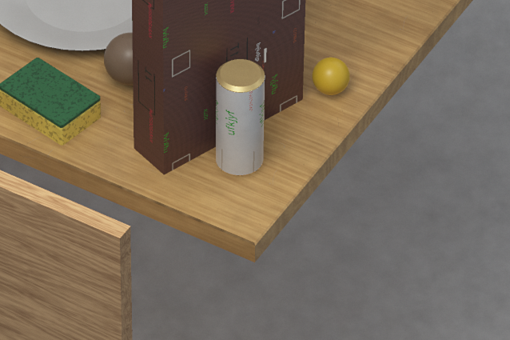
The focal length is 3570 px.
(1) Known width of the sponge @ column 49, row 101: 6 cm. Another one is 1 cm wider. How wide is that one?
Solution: 7 cm.
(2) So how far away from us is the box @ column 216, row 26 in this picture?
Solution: Approximately 325 cm.
